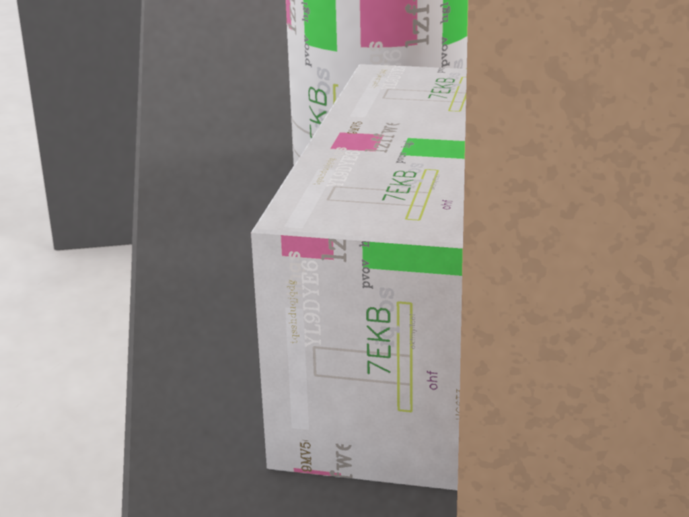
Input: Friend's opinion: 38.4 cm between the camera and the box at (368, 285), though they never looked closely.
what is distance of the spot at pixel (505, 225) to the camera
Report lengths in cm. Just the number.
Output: 20.9
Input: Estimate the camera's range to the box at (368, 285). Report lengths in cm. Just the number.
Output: 29.7
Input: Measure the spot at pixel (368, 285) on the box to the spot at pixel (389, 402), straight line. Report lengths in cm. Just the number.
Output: 3.4
